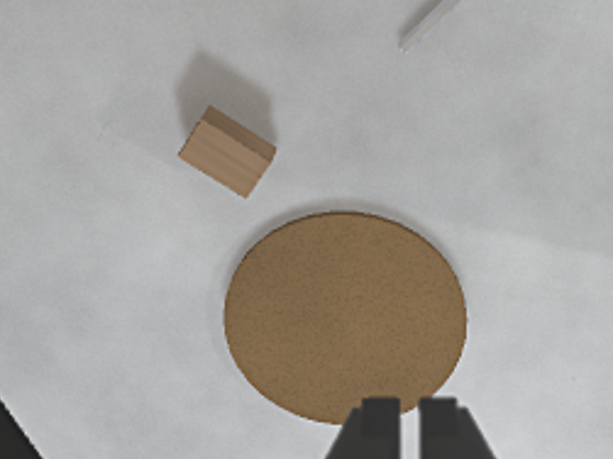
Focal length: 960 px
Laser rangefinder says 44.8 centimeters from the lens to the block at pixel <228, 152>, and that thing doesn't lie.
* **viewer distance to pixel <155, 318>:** 51.3 centimeters
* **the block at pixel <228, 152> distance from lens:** 44.8 centimeters
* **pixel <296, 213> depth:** 47.9 centimeters
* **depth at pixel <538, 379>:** 50.7 centimeters
